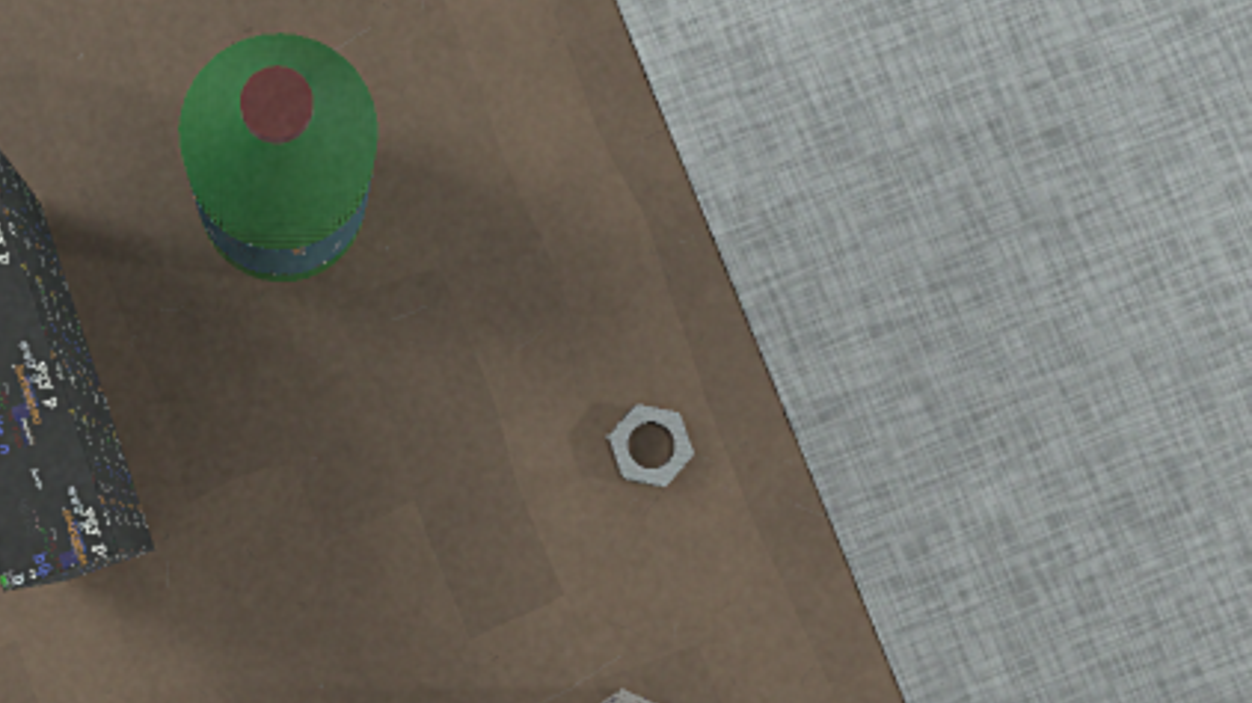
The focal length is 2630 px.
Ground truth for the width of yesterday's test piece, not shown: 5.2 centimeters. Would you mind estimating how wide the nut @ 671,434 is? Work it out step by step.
Distance from the camera ≈ 135.0 cm
Opposite edges: (606, 437), (691, 454)
Span in pixels = √((691 − 606)² + (454 − 437)²) = 87 px
Physical span = distance from the camera × span in pixels / focal length = 135.0 × 87 / 2630 = 4.5 cm
